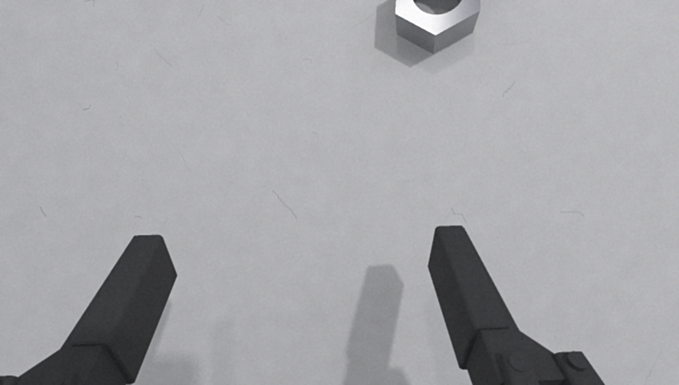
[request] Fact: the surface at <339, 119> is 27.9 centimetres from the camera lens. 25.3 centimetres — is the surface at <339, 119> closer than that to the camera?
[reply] No
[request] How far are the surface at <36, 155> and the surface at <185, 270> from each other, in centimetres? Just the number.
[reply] 17.6
